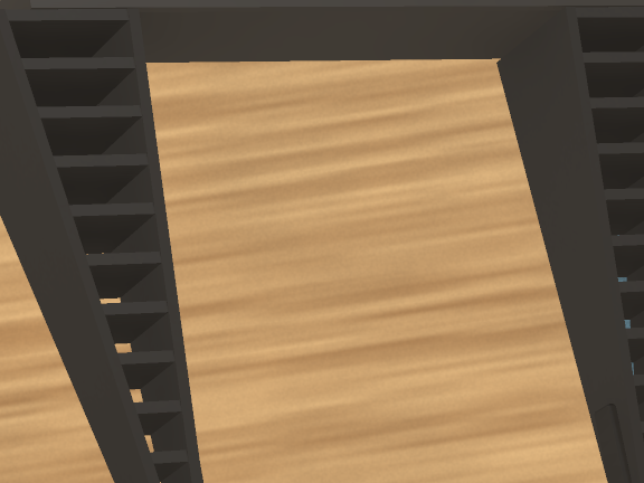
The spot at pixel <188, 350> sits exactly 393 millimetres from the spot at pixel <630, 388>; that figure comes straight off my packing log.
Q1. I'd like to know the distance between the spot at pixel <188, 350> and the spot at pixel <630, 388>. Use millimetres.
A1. 393 millimetres

